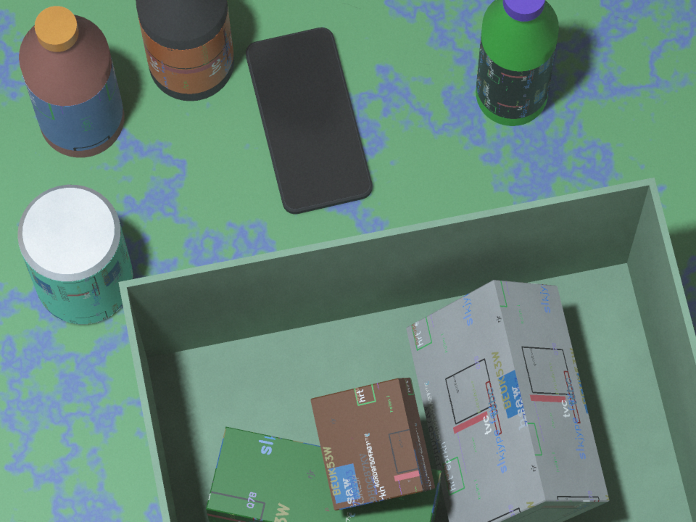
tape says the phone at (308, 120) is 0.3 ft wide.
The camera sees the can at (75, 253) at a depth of 7.9 ft.
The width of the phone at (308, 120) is 0.3 ft.
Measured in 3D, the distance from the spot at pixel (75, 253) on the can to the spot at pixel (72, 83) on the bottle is 0.5 ft.
